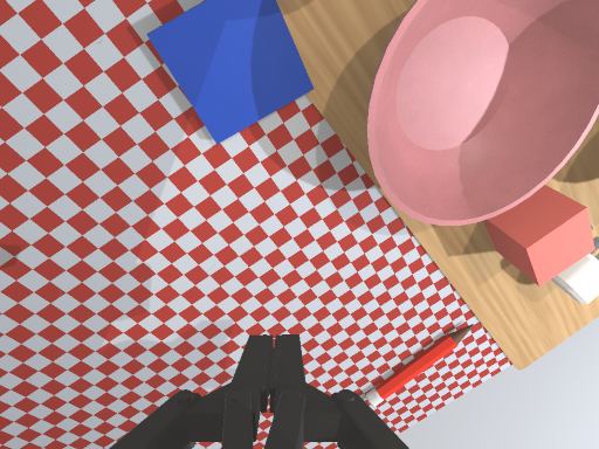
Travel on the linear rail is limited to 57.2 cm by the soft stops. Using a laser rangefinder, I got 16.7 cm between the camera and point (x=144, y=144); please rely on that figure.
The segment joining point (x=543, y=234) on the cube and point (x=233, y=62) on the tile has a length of 17.8 cm.
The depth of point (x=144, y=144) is 16.7 cm.
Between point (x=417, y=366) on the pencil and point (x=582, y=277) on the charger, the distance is 12.3 cm.
